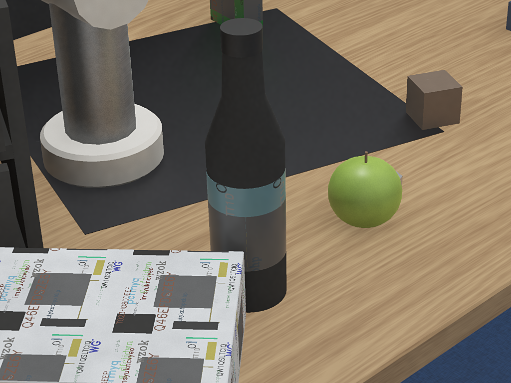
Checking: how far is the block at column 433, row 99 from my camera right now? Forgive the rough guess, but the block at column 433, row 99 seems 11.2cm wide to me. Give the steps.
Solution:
Physical size ~ 5.9 cm
Endpoints: (406, 104), (461, 95)
Apparent size = sqrt((461 - 406)**2 + (104 - 95)**2) = 56 px
Focal length ~ 1160 px
Distance from the camera = focal length * physical size / apparent size = 1160 * 5.9 / 56 = 122.2 cm
